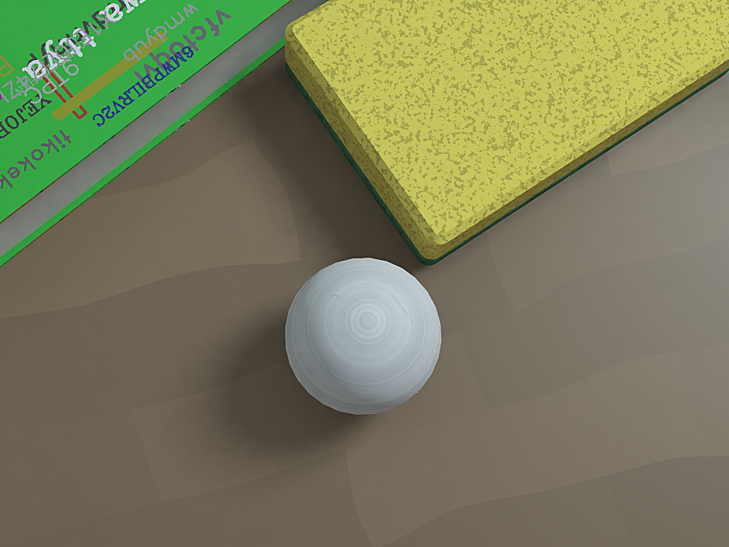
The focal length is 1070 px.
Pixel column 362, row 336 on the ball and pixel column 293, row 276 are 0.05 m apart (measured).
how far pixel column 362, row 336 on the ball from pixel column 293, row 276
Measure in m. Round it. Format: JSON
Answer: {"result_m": 0.05}
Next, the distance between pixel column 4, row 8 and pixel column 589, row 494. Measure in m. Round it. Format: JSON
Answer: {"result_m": 0.21}
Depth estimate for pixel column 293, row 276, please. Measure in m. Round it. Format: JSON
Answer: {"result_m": 0.3}
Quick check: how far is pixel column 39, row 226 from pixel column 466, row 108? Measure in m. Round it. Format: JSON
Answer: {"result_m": 0.12}
